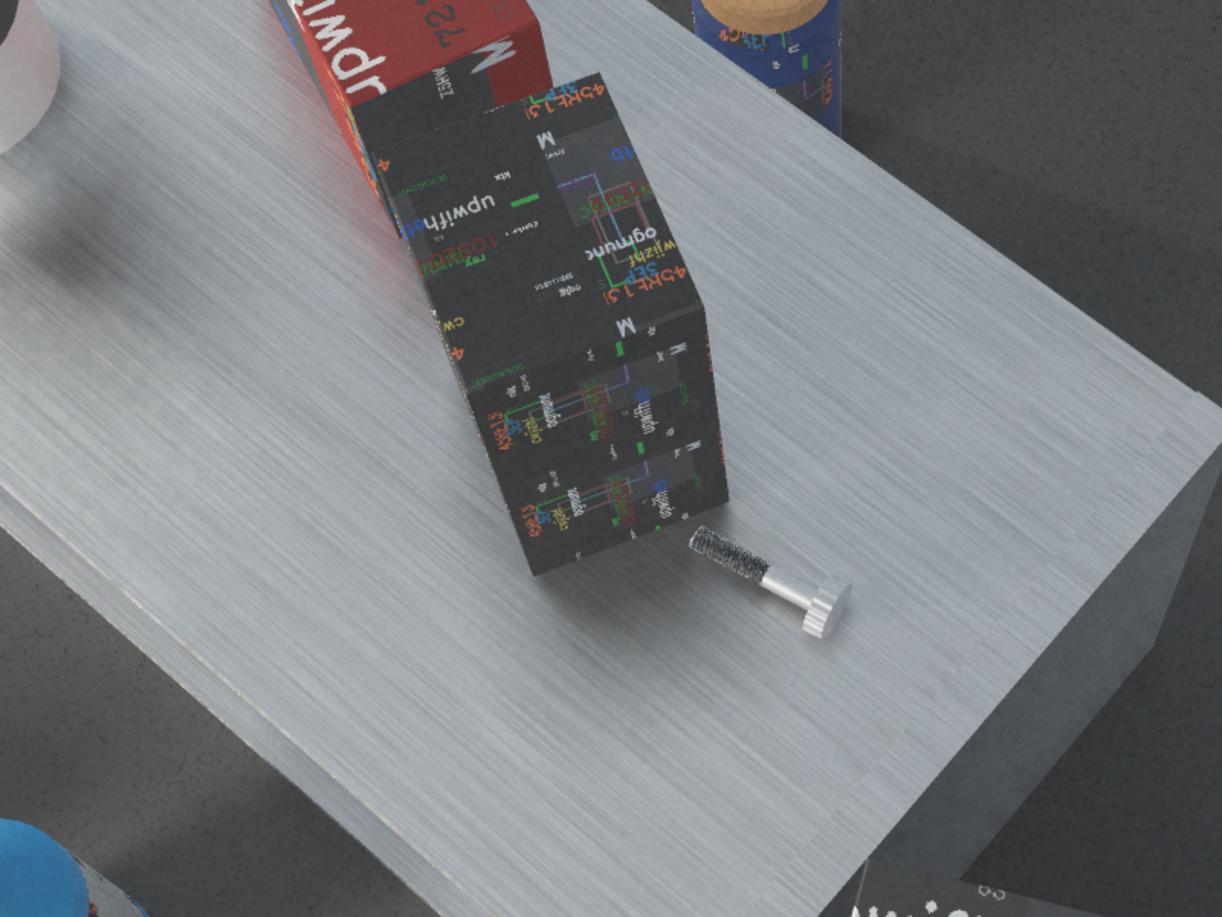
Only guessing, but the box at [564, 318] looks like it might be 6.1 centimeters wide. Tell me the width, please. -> In reality, the box at [564, 318] is 6.6 centimeters wide.
